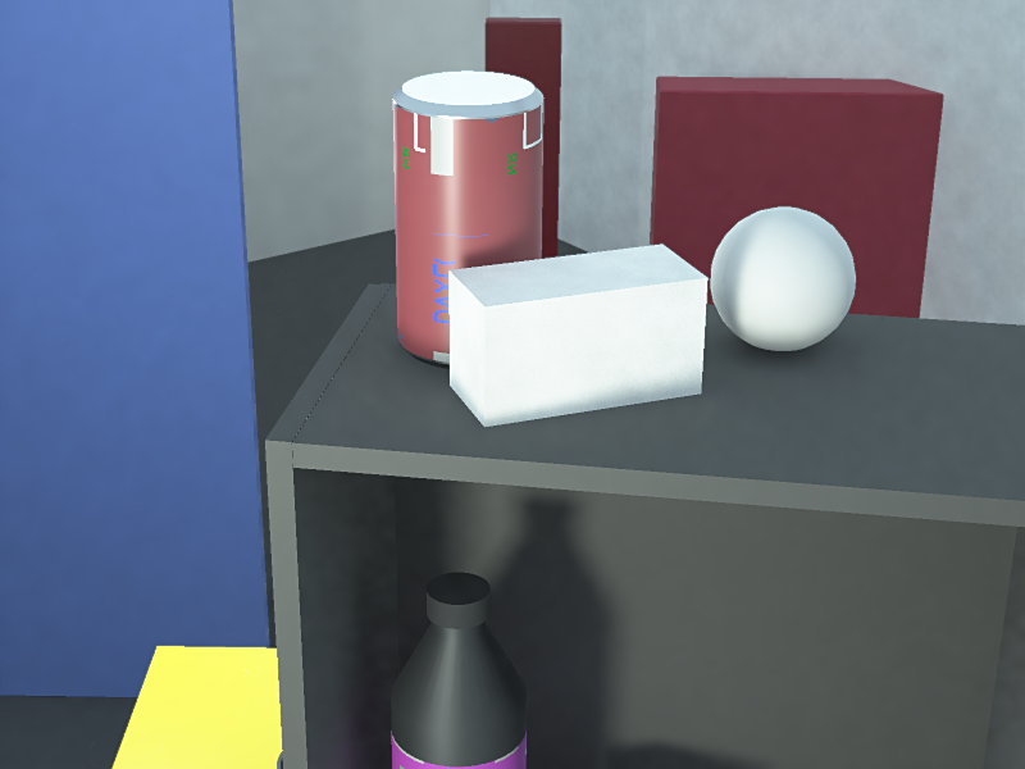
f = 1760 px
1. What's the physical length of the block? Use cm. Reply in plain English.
It's about 11.1 cm long.
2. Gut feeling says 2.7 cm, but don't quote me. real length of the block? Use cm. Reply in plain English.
Around 11.1 cm, longest side.
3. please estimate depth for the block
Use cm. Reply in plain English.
The block sits about 73.6 cm away.
